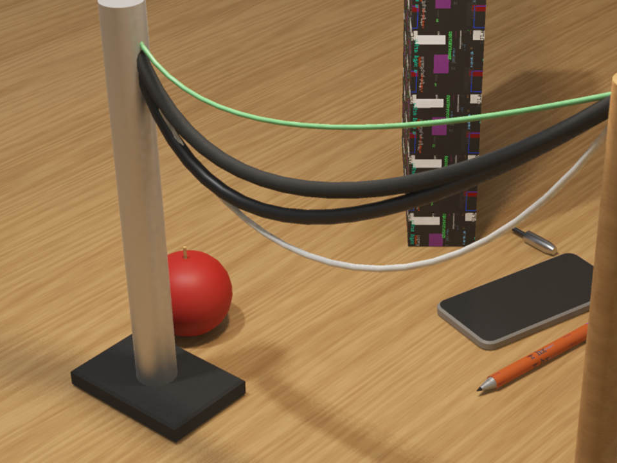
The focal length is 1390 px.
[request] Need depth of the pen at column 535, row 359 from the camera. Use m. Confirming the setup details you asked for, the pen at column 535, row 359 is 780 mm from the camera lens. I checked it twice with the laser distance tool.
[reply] 0.78
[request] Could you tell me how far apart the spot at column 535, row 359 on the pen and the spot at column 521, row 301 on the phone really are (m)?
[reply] 0.059
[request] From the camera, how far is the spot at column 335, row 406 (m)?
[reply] 0.759
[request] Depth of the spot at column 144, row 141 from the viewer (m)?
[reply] 0.684
